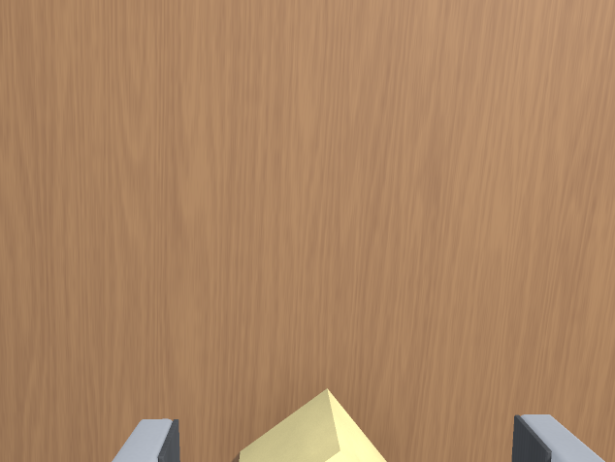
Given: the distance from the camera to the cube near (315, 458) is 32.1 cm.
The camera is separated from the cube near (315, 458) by 32.1 cm.
